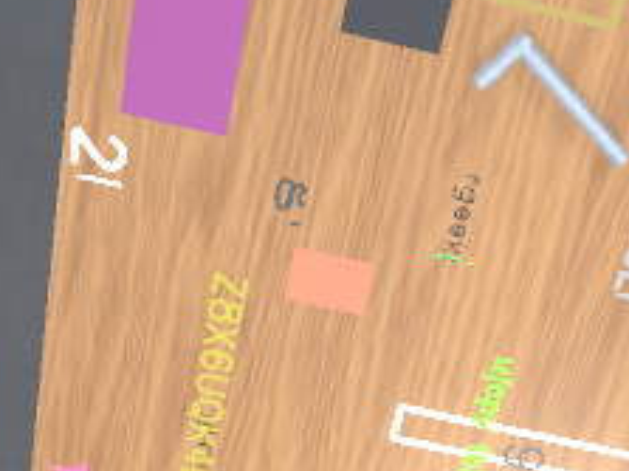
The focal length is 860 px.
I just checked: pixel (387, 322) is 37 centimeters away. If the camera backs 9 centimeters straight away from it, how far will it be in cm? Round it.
46 centimeters

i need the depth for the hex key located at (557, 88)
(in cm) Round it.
33 centimeters

